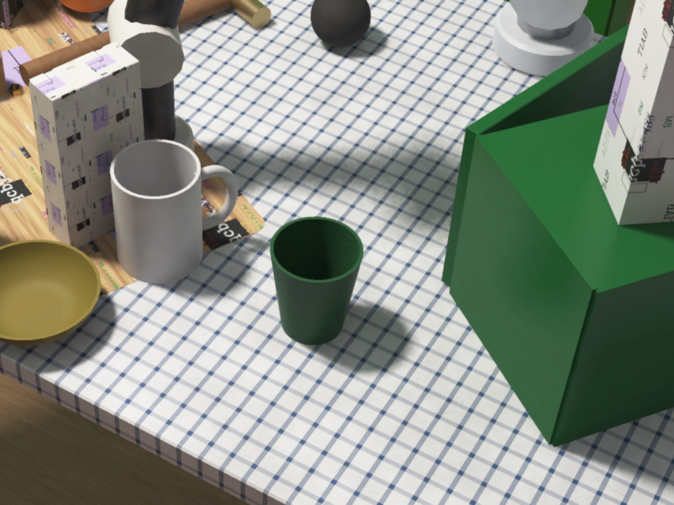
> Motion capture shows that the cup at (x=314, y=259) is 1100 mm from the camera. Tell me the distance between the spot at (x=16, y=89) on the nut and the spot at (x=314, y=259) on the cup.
402 mm.
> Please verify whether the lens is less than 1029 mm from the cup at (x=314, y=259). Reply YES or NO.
NO.
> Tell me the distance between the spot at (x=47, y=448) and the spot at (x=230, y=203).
926 mm.
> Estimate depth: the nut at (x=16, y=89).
1307 mm.
